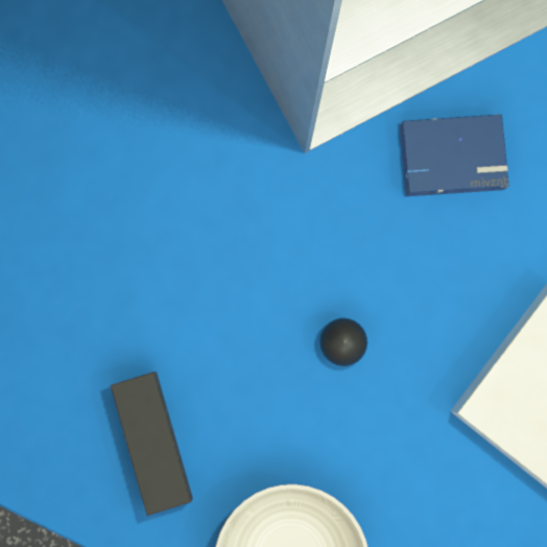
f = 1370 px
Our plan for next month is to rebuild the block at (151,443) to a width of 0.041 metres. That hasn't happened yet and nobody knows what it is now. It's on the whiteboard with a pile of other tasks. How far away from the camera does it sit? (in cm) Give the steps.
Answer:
True size ≈ 4.2 cm
Opposite edges: (129, 449), (175, 436)
Size in pixels = sqrt((175 - 129)^2 + (449 - 436)^2) = 48 px
Distance = focal length * true size / size in pixels = 1370 * 4.2 / 48 = 119.9 cm
